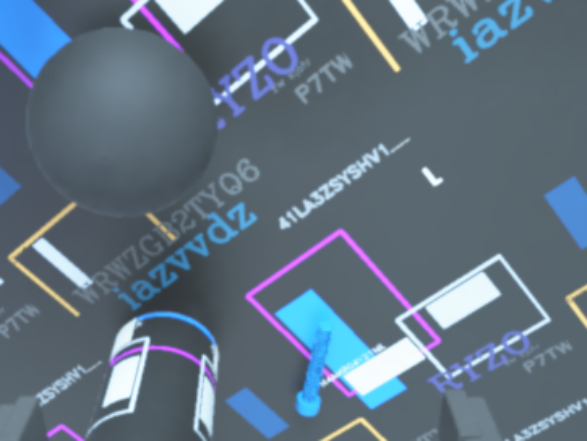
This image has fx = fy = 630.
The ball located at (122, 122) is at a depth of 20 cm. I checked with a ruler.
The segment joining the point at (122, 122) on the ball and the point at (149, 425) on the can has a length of 12.3 cm.
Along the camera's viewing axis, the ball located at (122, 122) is 20 cm out.
